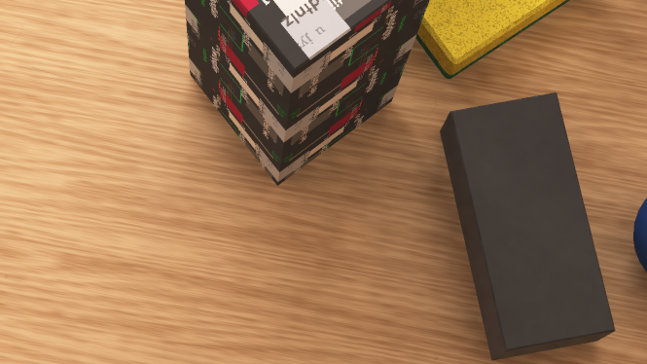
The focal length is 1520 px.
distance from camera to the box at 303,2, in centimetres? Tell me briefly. Relative to the camera, the box at 303,2 sits at a depth of 58.3 cm.
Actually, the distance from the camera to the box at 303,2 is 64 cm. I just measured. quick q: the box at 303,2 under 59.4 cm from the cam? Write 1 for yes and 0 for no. 0
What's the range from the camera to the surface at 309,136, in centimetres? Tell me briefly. The distance between the lens and the surface at 309,136 is 77.7 cm.
